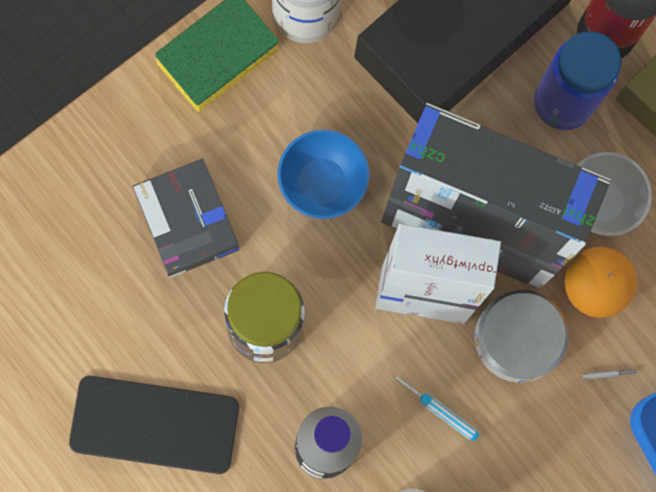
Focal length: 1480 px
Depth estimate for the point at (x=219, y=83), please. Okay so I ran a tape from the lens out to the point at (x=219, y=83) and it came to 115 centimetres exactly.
115 centimetres
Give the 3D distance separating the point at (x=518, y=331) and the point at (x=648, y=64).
Around 23 centimetres
